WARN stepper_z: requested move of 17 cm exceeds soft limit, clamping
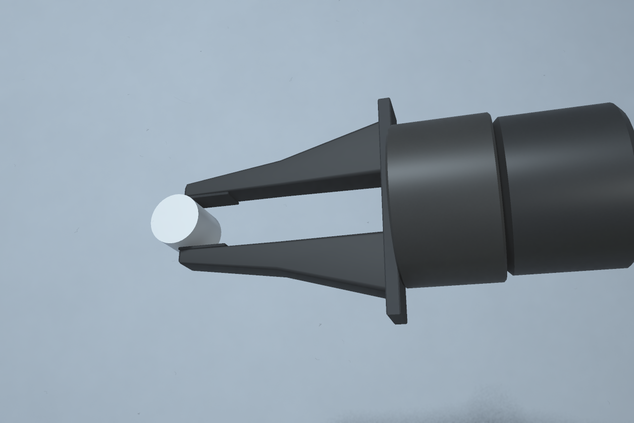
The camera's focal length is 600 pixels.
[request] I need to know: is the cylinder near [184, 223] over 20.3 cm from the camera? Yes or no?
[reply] Yes.
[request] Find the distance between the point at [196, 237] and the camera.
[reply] Its depth is about 28.6 cm.
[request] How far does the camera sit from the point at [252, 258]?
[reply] The point at [252, 258] sits about 27.4 cm away.
